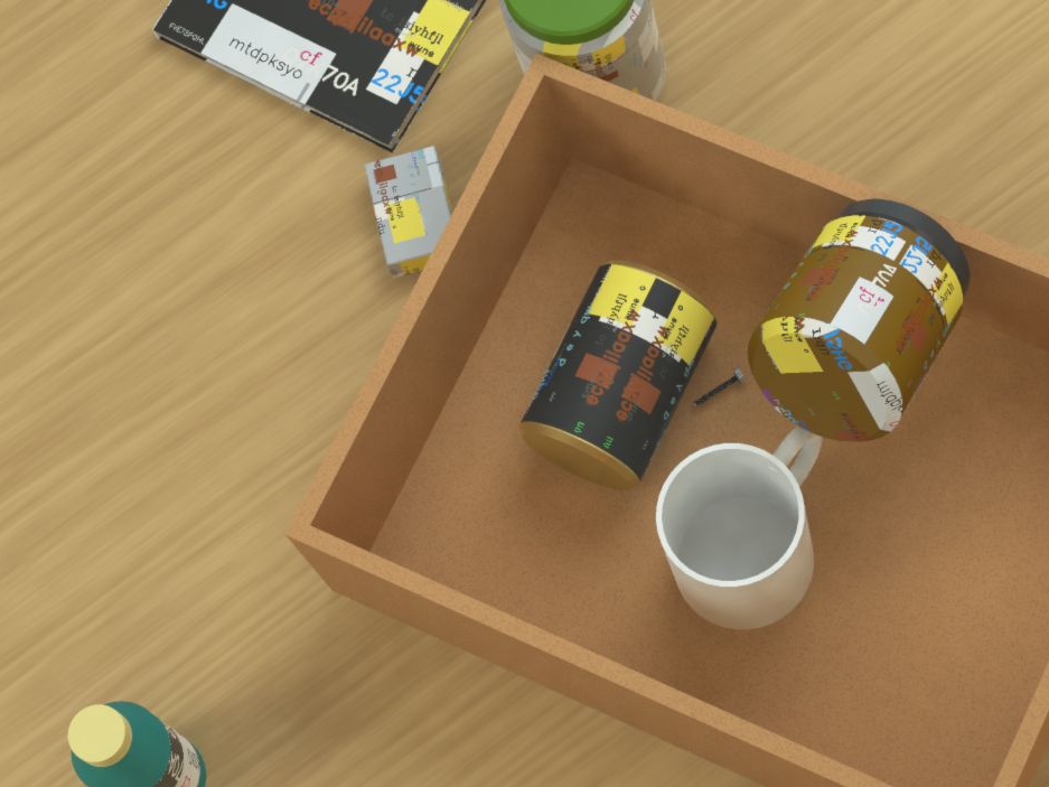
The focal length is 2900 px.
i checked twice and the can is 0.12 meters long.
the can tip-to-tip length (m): 0.12
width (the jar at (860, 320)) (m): 0.09
